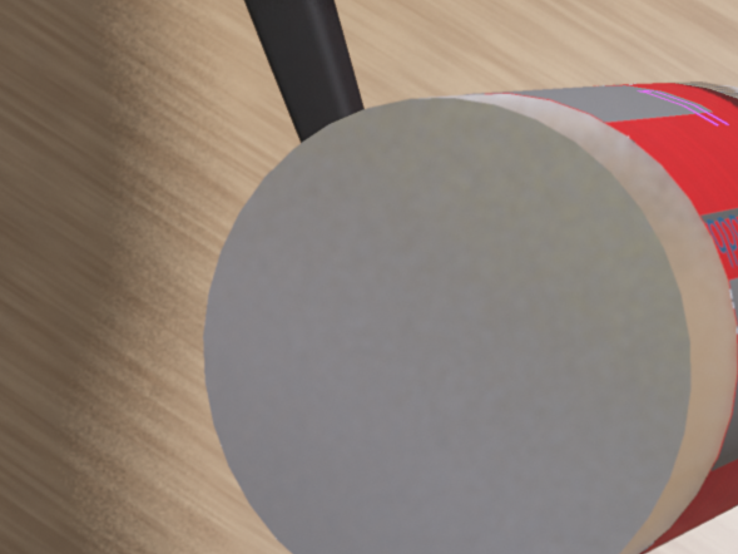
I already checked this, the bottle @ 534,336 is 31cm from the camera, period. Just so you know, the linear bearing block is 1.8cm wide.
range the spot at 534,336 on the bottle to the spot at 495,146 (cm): 2
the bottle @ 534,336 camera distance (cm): 31
